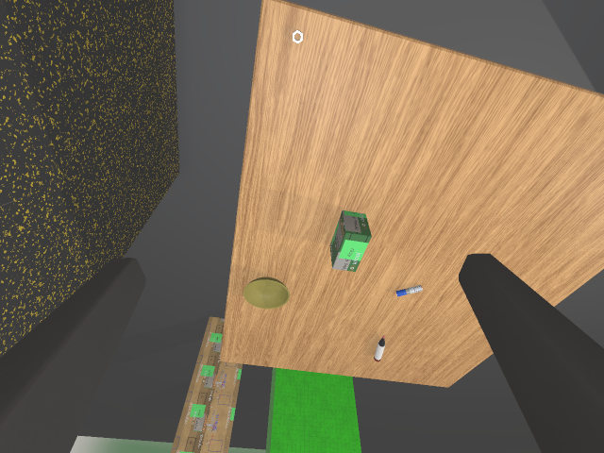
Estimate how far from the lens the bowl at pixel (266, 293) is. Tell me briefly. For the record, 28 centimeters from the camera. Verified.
According to the information above, 28 centimeters.
